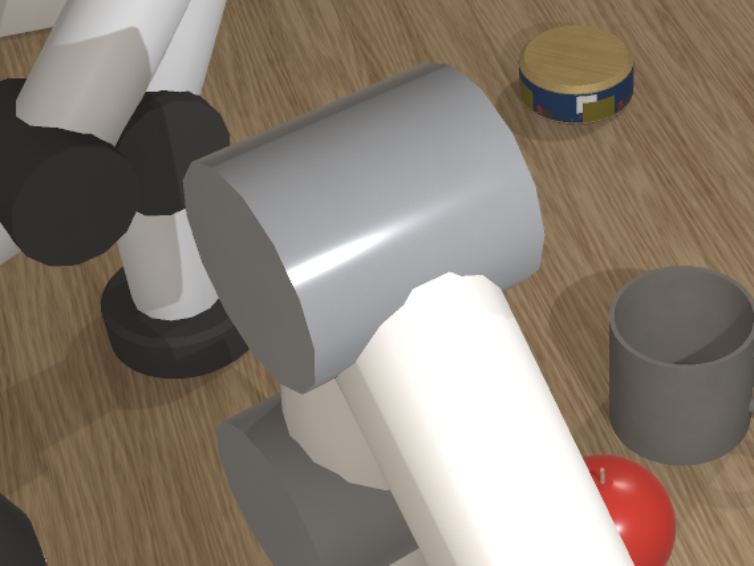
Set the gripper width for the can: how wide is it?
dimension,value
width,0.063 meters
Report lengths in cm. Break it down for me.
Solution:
Real size ≈ 6.3 cm (from the question)
Answer: 6.3 cm
